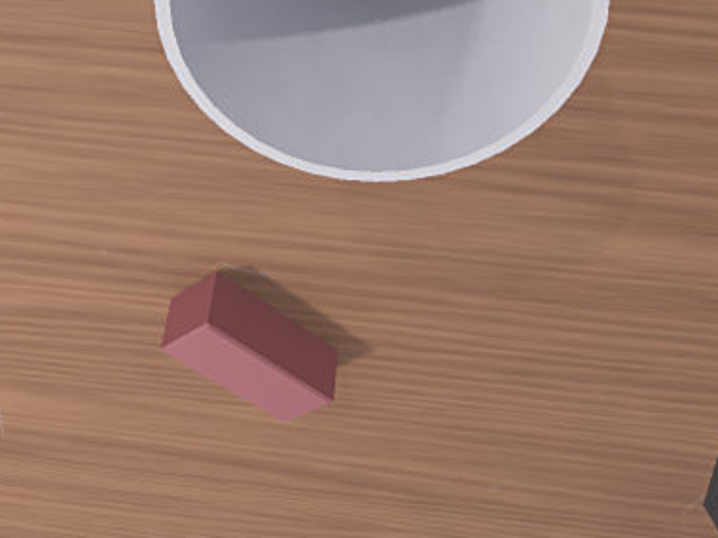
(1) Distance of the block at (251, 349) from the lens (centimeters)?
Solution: That's 39.5 centimetres.
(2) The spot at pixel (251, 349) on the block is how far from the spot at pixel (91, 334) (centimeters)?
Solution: Approximately 9.5 centimetres.
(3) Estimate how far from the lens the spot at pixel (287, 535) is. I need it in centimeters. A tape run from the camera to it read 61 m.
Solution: That 61 m doesn't fit this picture. I'd estimate 60.9 centimetres.
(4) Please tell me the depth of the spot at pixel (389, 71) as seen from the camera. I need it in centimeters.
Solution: 23.6 centimetres or so.
